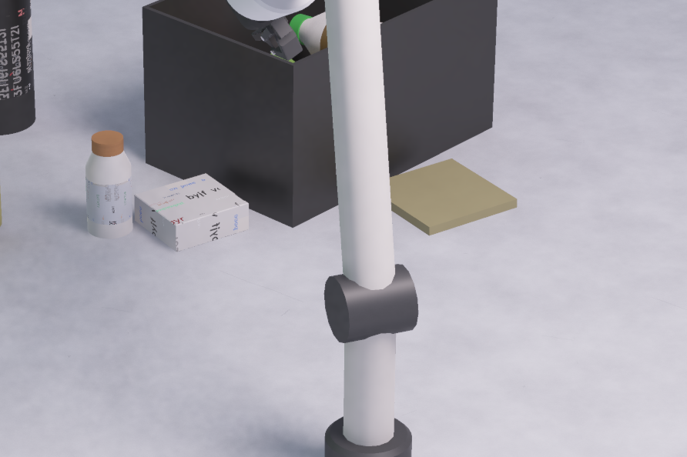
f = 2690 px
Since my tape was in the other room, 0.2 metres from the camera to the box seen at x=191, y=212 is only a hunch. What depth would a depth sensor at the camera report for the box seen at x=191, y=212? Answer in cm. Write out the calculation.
True size ≈ 9.6 cm
Edge pixels: (143, 226), (240, 197)
Size in the image = sqrt((240 - 143)^2 + (226 - 197)^2) = 101 px
Distance = focal length * true size / size in the image = 2690 * 9.6 / 101 = 255.7 cm
